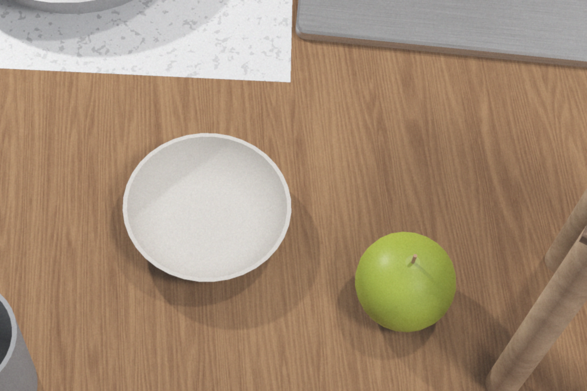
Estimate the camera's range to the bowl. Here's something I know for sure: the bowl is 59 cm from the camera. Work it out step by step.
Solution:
Depth ≈ 59.0 cm, as given
So the depth is 59.0 cm.
